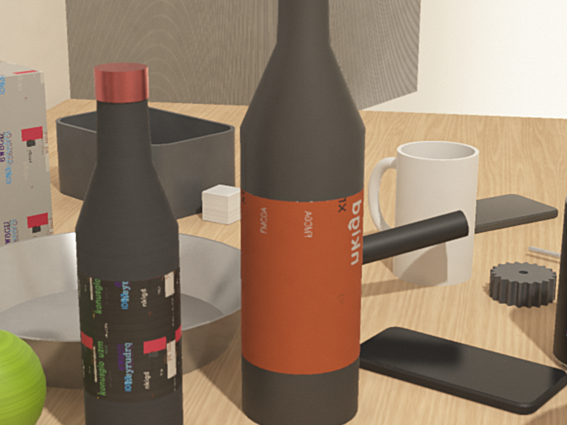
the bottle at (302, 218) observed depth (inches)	27.3
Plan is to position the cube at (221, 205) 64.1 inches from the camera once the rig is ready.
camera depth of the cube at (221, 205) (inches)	45.1
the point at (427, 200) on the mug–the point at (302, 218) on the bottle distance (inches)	11.6
